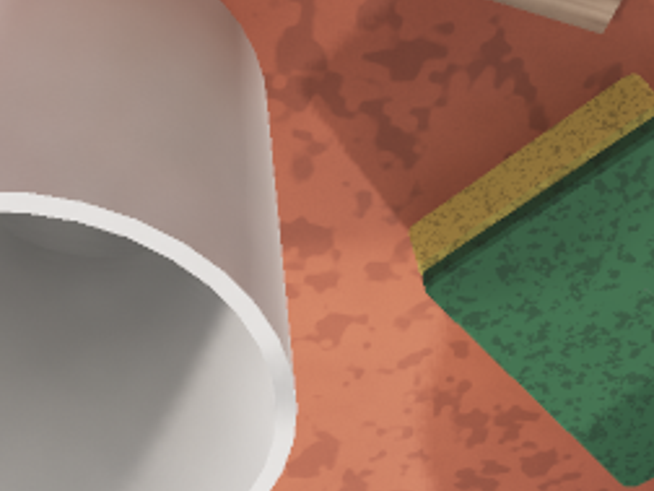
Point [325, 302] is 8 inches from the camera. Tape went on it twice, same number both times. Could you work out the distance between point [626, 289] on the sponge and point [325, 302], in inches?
2.3
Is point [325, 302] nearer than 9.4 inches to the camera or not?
yes
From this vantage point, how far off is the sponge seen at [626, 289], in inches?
7.2
